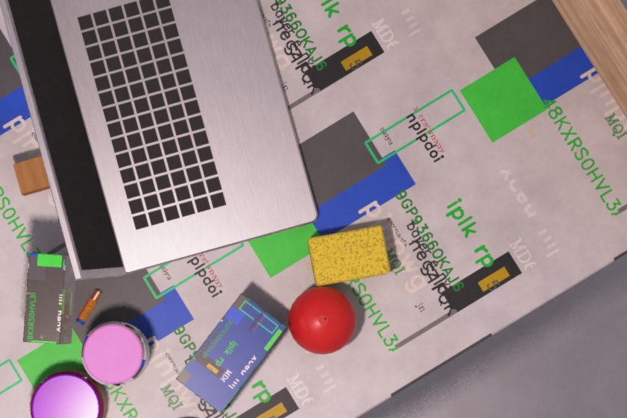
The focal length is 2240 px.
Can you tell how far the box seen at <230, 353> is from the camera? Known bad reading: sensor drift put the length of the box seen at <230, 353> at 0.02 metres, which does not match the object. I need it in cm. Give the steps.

Physical span: about 12.4 cm
Edges: (198, 396), (263, 310)
Span in pixels = sqrt((263 - 198)^2 + (396 - 310)^2) = 108 px
Depth = focal length * physical span / span in pixels = 2240 * 12.4 / 108 = 257.2 cm
